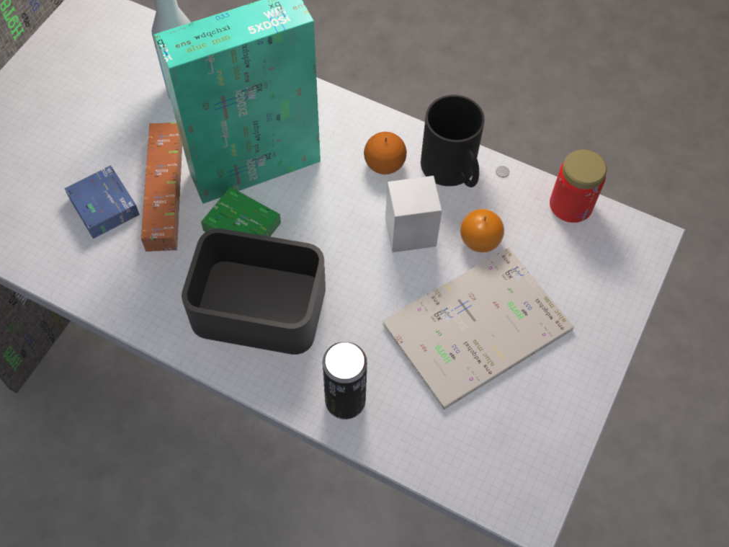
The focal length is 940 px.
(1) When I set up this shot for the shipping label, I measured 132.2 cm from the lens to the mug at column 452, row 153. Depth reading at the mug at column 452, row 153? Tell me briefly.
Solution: The answer is 132.2 cm.
